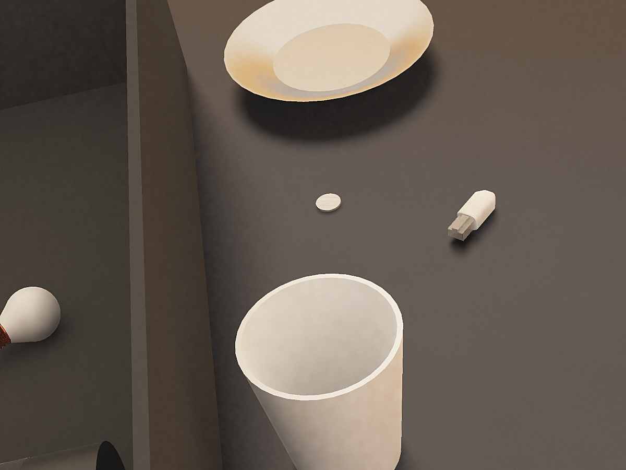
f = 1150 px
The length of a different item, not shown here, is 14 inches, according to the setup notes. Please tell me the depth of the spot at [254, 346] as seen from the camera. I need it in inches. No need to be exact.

It's about 24 inches away.

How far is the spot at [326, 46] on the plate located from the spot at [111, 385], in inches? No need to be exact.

Around 15 inches, point to point.

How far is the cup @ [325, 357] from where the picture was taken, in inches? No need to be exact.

Somewhere near 26 inches.

